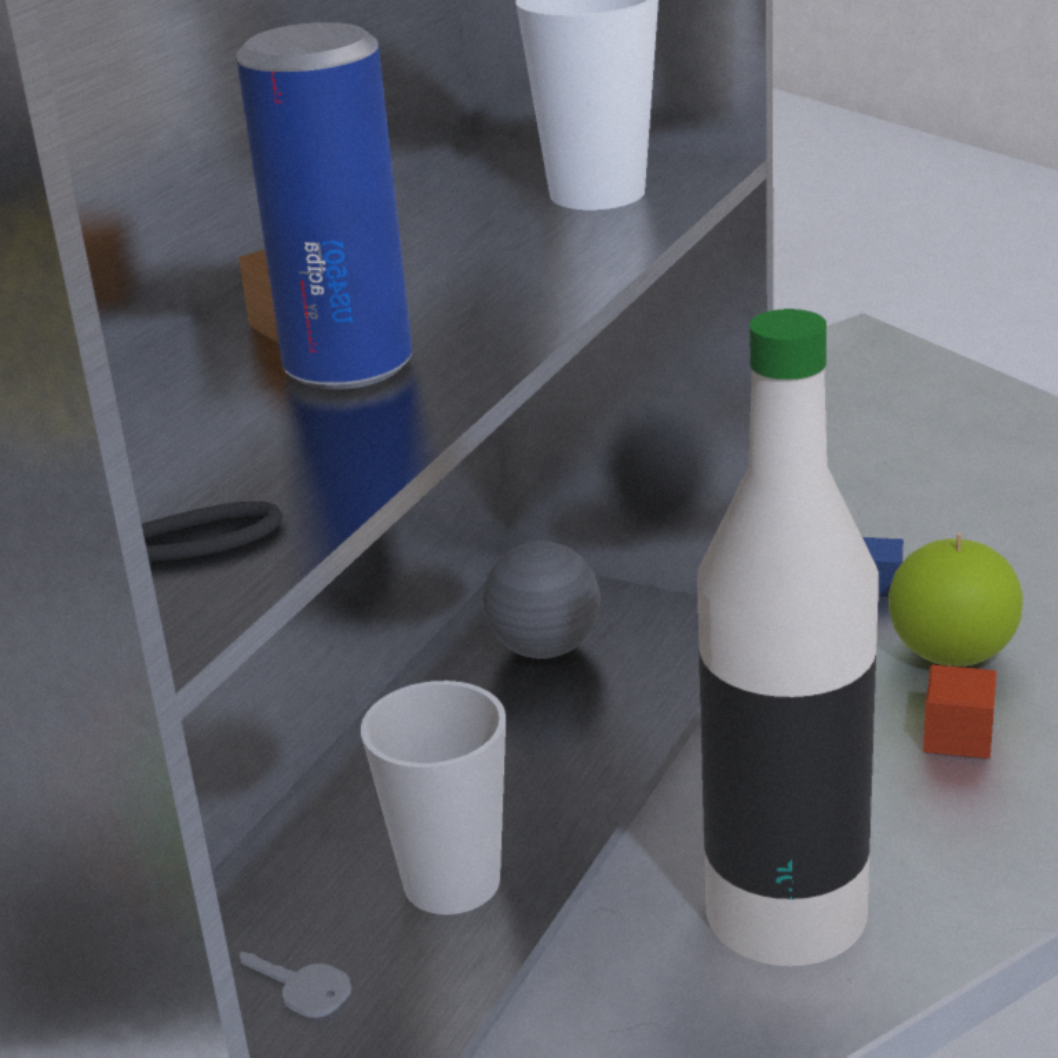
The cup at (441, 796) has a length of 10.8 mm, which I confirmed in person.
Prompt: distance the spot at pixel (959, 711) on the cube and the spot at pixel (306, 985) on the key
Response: Somewhere around 36.1 centimeters.

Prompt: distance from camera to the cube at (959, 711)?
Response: Roughly 92.9 centimeters from the viewpoint.

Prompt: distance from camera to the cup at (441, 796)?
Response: I'd say 80.5 centimeters.

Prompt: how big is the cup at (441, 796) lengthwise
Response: About 10.8 centimeters, going by the photo. Is 10.8 mm a typo?

